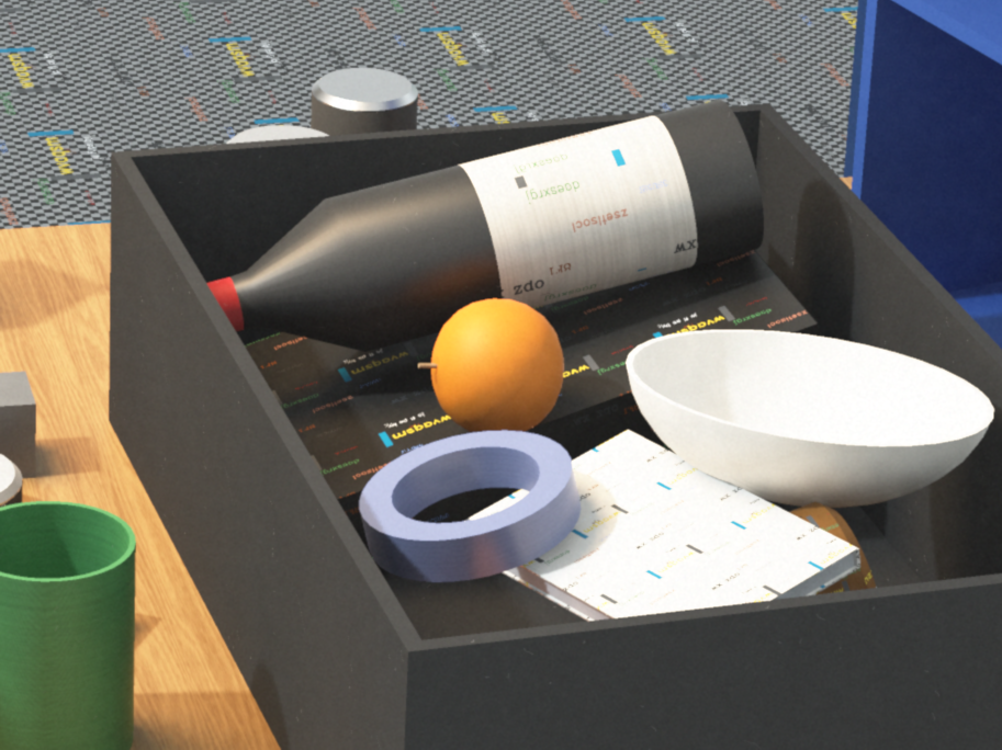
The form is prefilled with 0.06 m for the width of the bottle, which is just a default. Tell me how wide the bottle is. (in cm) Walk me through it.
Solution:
Depth: about 247.7 cm
Endpoints: (464, 163), (500, 298)
Span in pixels = sqrt((500 - 464)^2 + (298 - 163)^2) = 140 px
Focal length: about 4460 px
True span = depth * span in pixels / focal length = 247.7 * 140 / 4460 = 7.8 cm
